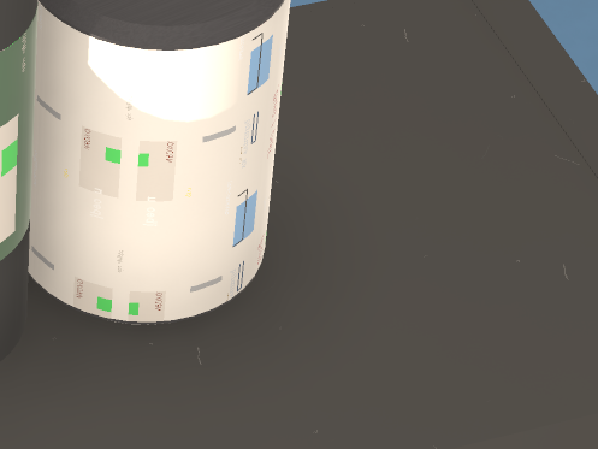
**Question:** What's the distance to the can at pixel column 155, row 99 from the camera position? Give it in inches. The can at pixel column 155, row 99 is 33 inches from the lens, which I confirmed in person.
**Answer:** It's 33 inches, as stated.

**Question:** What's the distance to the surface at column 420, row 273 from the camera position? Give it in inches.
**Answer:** 36.4 inches.

